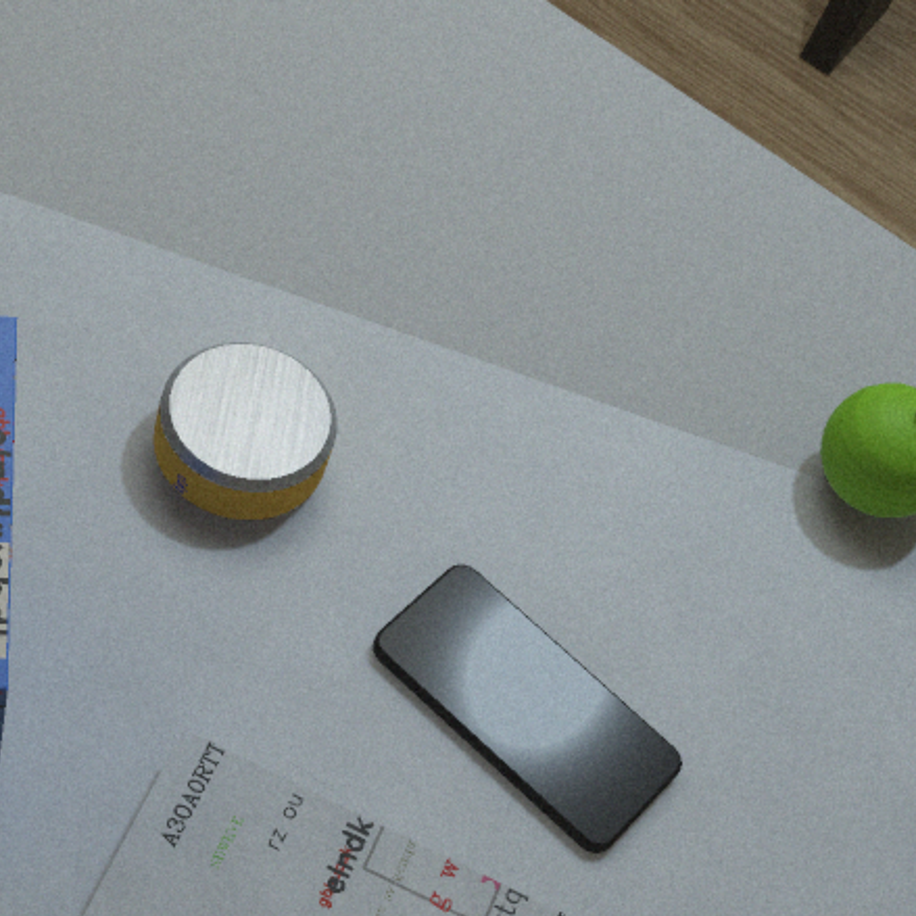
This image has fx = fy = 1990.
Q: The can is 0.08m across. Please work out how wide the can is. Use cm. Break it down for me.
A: Real size ~ 8.0 cm (given)
So the width is 8.0 cm.
